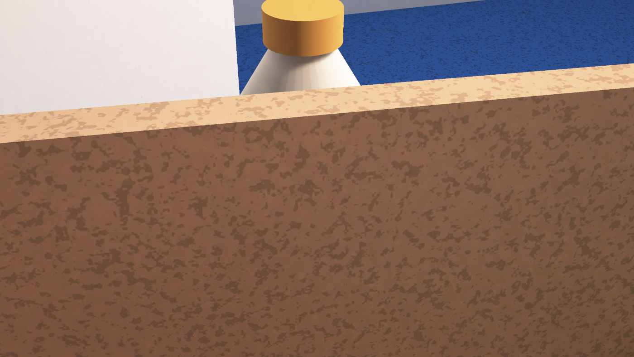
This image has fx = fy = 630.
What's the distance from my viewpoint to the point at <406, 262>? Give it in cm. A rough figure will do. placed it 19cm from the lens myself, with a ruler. 19cm
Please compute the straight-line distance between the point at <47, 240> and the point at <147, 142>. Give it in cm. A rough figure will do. 4cm
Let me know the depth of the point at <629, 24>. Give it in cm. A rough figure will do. 322cm
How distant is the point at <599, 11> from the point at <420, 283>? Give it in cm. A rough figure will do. 364cm
